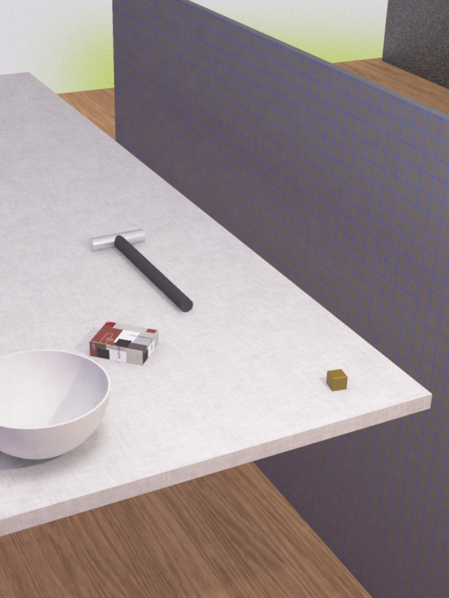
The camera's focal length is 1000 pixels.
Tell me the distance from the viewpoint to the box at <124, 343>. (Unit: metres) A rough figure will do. 1.6 meters
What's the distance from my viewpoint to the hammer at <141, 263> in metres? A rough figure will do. 1.9 meters
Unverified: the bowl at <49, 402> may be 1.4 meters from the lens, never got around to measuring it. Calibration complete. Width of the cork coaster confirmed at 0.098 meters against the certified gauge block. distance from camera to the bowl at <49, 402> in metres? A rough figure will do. 1.5 meters
